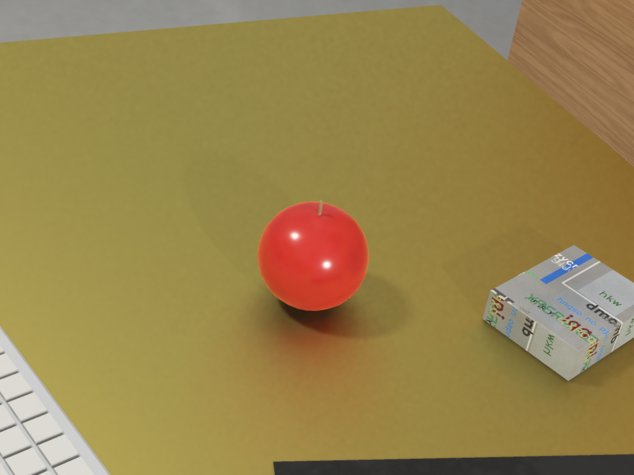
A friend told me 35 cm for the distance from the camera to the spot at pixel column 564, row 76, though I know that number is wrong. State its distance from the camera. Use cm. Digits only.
120
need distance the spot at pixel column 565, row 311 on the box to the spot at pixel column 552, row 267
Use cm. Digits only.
5
